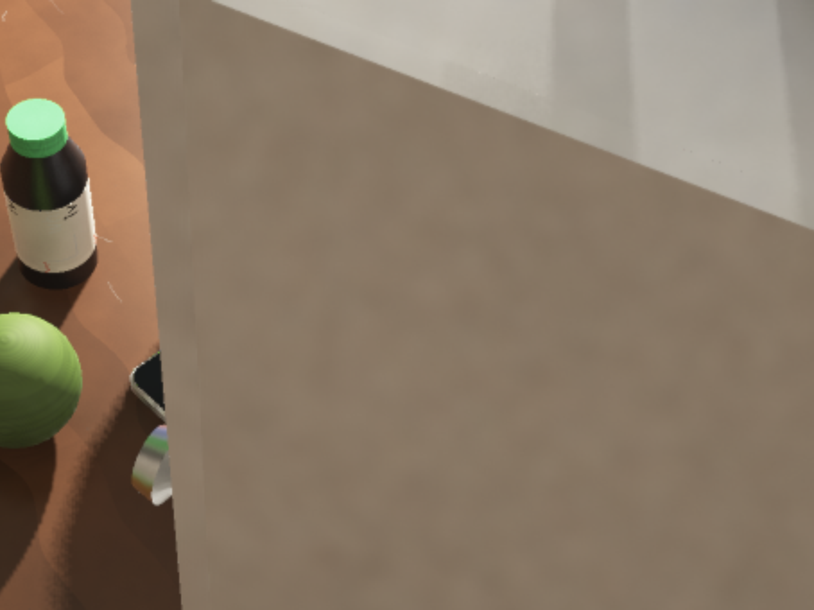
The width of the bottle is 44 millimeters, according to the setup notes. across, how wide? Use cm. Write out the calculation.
Real size ≈ 4.4 cm (your figure)
Answer: 4.4 cm
